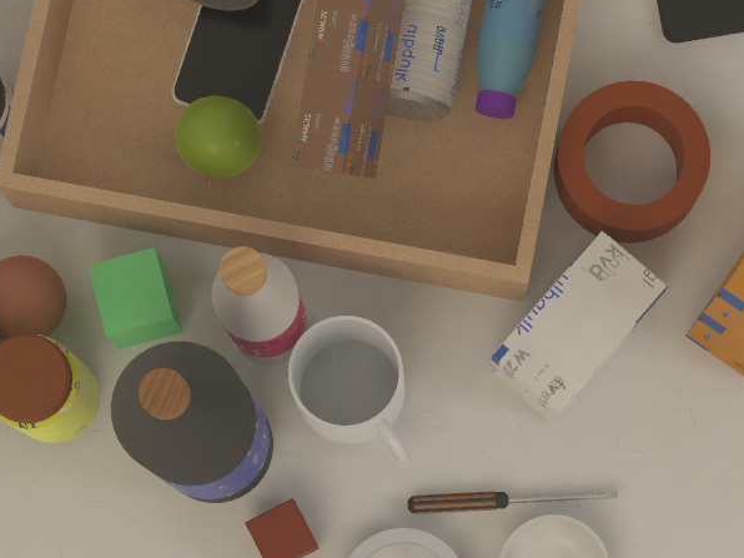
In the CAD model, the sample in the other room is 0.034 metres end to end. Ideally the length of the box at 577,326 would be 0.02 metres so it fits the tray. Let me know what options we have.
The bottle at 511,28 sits 1.54 metres from the camera.
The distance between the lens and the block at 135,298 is 1.5 metres.
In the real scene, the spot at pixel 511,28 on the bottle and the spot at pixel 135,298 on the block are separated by 0.35 metres, point to point.
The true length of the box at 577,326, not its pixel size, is 0.13 metres.
